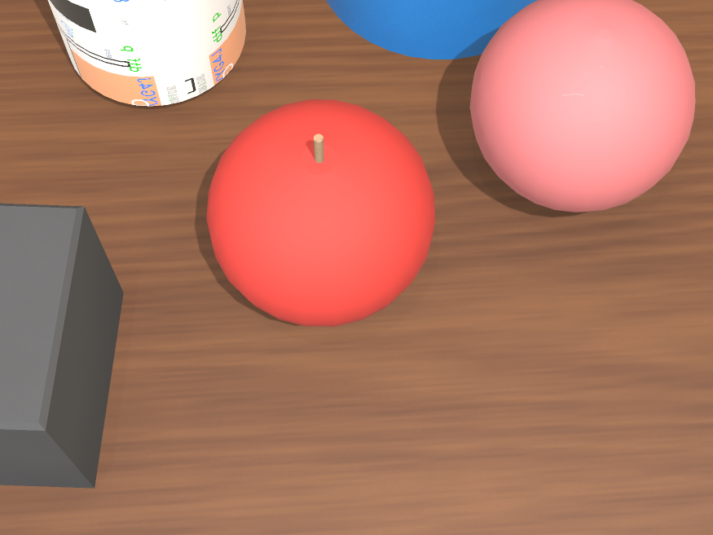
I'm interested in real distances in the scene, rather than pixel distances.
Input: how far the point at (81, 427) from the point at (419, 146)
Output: 14 centimeters.
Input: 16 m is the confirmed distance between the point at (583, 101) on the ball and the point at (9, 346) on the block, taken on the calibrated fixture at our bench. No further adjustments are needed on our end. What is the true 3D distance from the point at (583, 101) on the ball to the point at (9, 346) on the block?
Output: About 16 centimeters, going by the photo. Is 16 m a typo?
